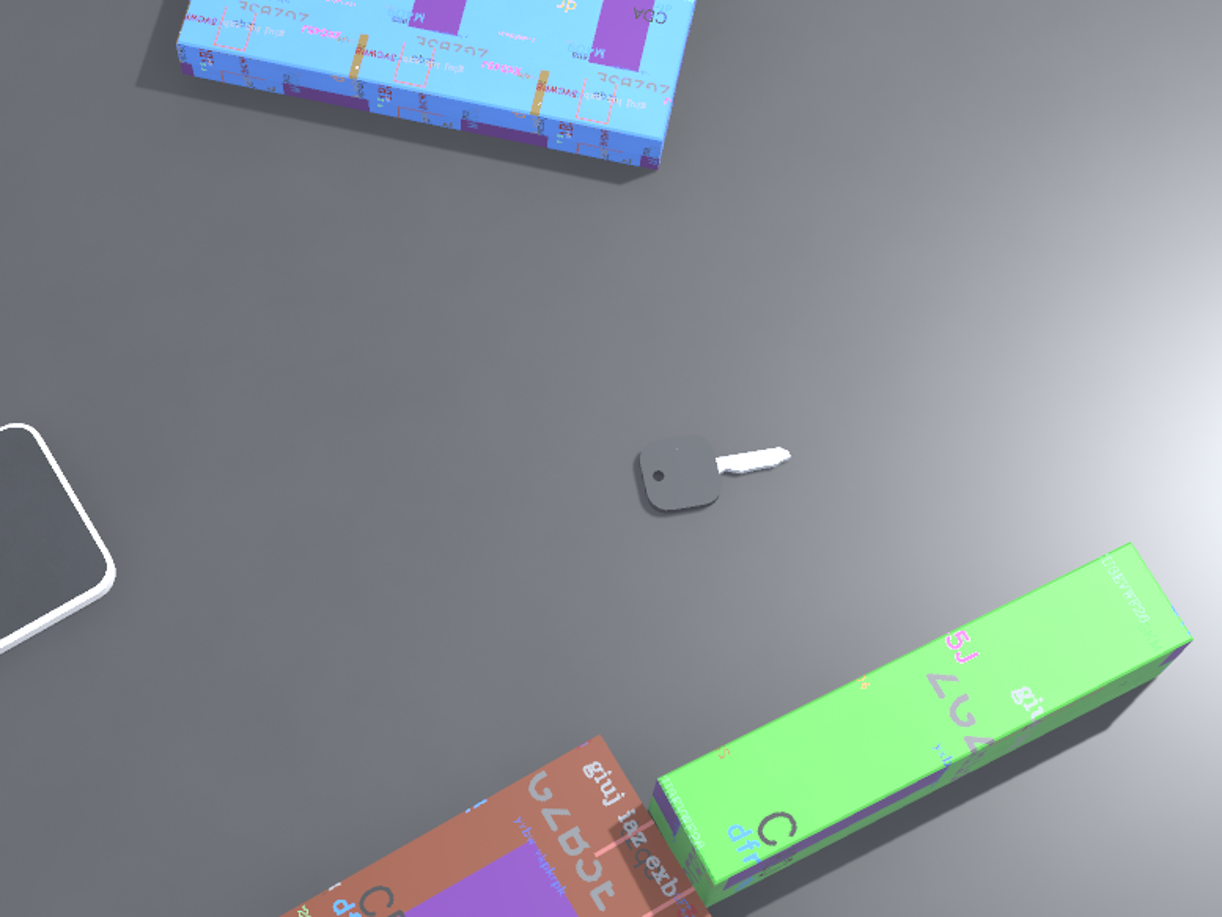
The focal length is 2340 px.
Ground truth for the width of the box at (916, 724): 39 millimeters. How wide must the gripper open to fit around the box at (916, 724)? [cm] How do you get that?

Physical span ≈ 3.9 cm (as stated)
So the width is 3.9 cm.
